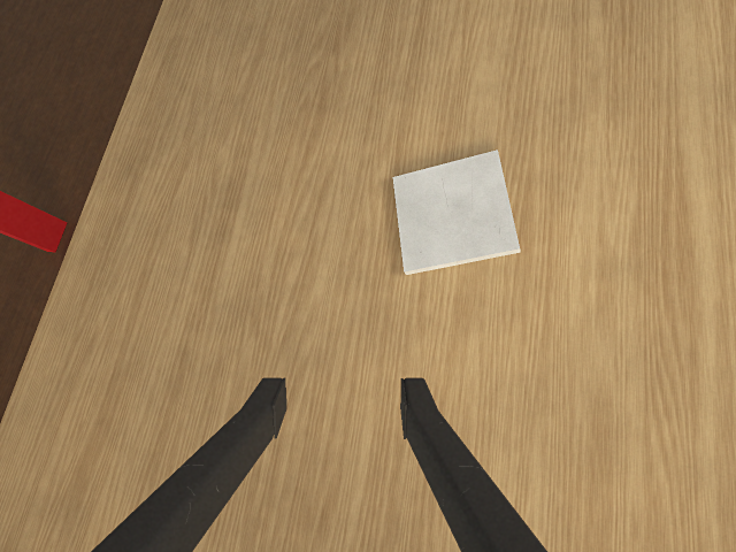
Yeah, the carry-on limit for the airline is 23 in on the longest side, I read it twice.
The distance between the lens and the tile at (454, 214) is 12 in.
